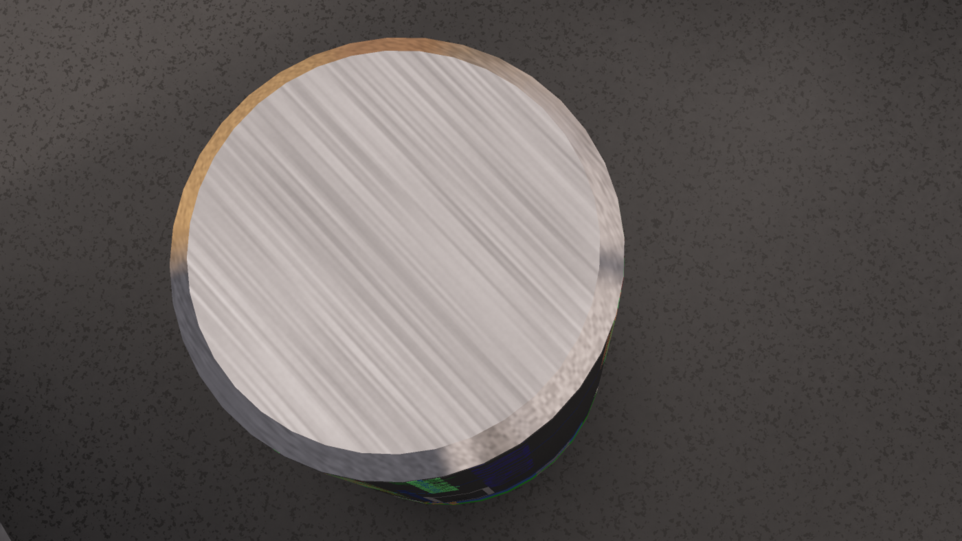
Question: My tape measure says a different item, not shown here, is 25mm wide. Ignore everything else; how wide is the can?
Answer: 73mm

